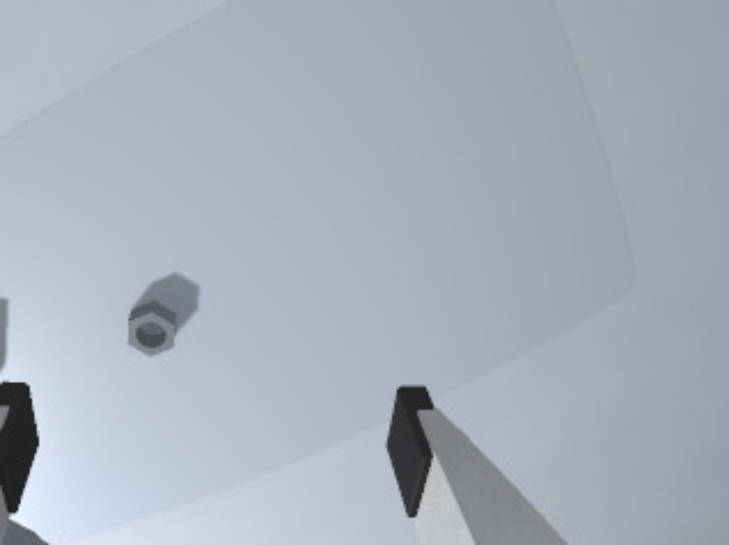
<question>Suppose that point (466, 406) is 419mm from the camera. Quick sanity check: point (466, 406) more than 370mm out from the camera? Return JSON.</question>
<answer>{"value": true}</answer>
